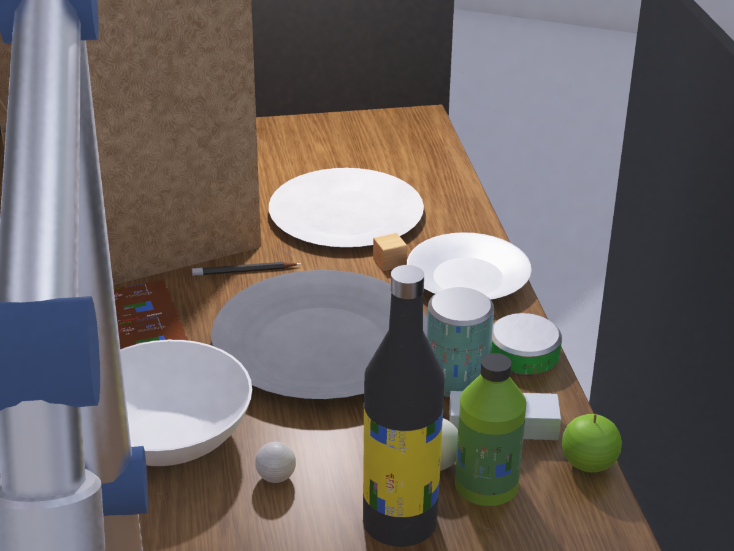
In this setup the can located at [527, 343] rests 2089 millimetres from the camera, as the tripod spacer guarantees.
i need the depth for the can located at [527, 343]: 2089 millimetres
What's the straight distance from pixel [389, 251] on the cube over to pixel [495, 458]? 605 millimetres
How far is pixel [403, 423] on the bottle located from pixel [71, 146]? 731 millimetres
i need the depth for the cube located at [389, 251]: 2320 millimetres
